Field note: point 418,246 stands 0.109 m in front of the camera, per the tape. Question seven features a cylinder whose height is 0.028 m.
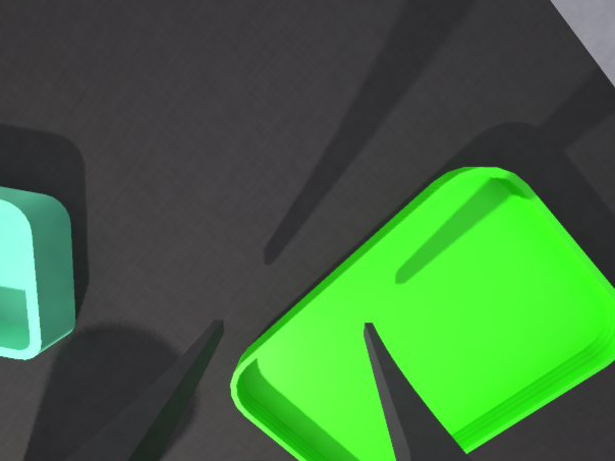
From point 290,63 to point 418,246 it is 0.081 m.
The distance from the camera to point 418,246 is 0.109 m.
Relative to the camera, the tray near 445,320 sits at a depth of 0.115 m.
